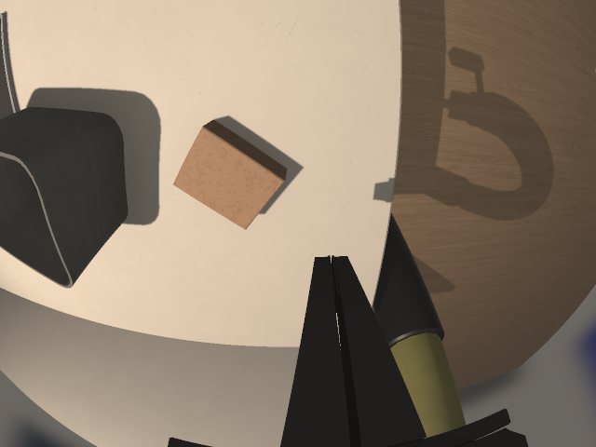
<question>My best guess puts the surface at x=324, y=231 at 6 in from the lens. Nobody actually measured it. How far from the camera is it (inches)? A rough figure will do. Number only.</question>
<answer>8</answer>
